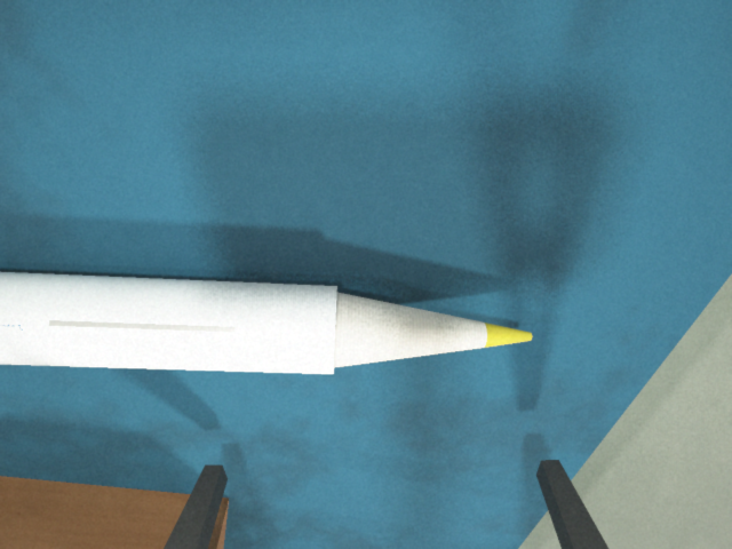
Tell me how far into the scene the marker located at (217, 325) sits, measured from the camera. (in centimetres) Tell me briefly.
Depth: 7.1 cm.
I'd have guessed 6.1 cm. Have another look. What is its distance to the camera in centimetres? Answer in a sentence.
Its depth is about 7.1 cm.
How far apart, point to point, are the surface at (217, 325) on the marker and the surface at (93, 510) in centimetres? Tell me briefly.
About 8.8 cm, straight-line.
